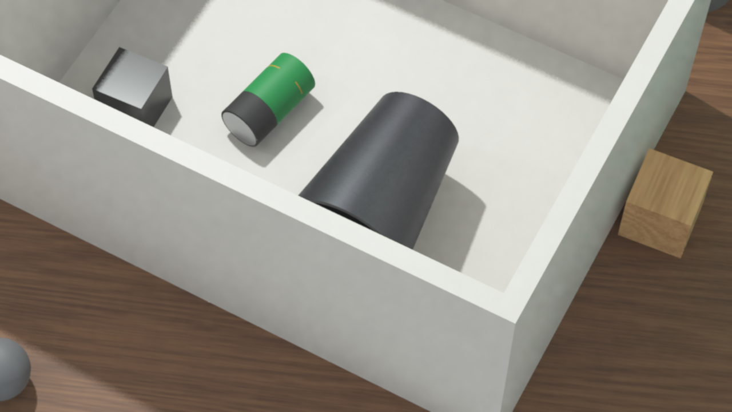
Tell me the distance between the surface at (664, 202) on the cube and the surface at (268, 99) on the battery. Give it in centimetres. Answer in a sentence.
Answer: I'd say 27.2 centimetres.
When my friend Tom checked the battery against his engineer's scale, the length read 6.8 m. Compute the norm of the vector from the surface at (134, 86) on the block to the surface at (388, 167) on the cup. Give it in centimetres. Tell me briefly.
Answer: About 19.5 centimetres, straight-line.
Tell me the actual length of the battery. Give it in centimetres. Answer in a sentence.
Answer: About 6.8 centimetres, going by the photo. Is 6.8 m a typo?
